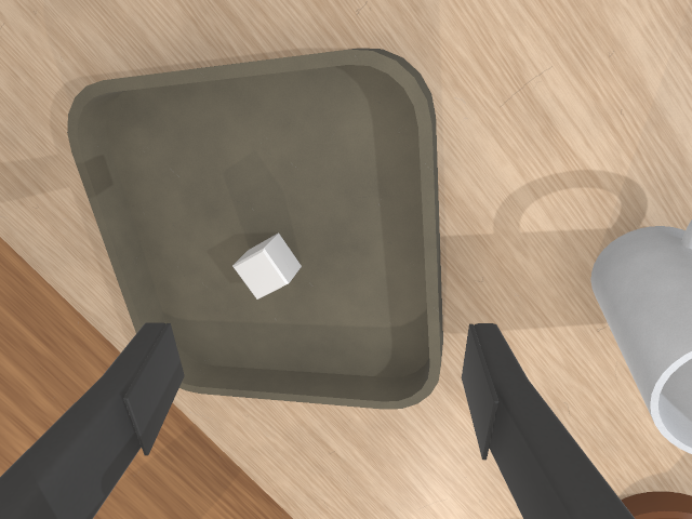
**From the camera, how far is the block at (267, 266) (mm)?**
Approximately 315 millimetres

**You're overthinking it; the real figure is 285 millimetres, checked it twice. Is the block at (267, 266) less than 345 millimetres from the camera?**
Yes

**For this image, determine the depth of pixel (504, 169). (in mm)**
Approximately 256 millimetres

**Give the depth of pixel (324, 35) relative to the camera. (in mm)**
Approximately 248 millimetres

